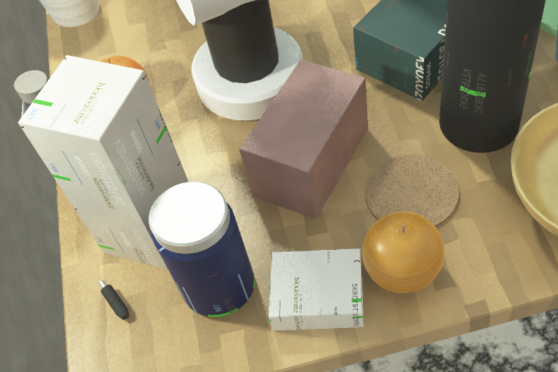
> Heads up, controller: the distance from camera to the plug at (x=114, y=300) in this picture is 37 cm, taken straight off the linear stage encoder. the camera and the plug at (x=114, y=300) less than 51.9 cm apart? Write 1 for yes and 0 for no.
1
